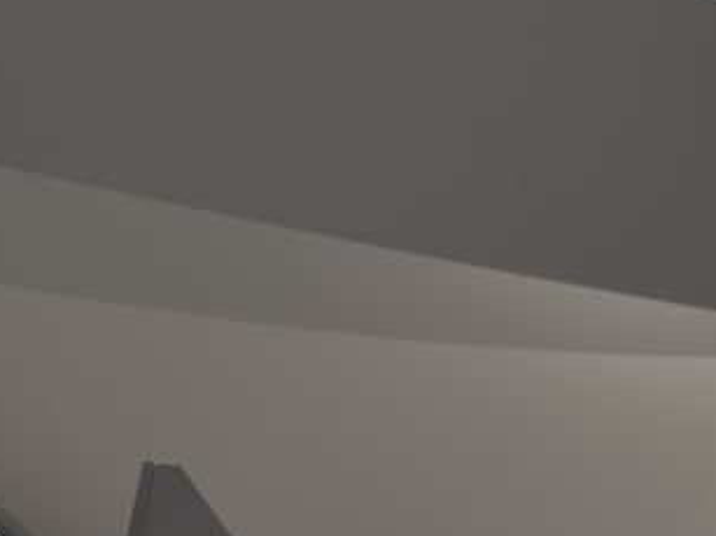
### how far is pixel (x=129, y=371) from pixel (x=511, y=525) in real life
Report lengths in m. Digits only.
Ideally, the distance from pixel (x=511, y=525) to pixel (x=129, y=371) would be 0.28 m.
0.132

